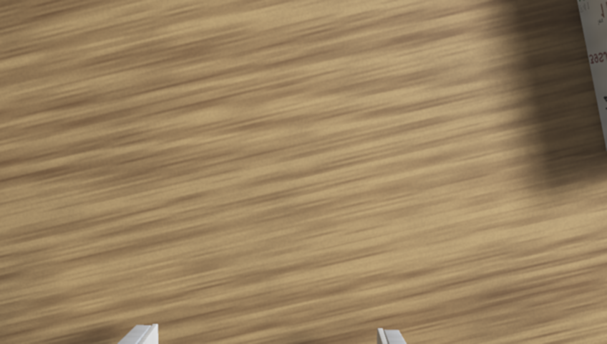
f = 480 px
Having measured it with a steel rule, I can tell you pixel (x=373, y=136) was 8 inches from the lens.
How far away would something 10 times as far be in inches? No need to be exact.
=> 80 inches
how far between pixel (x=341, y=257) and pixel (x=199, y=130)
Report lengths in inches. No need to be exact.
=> 3 inches
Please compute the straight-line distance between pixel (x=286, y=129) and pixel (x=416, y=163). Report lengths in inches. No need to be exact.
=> 2 inches
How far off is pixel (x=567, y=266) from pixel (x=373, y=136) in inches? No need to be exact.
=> 4 inches
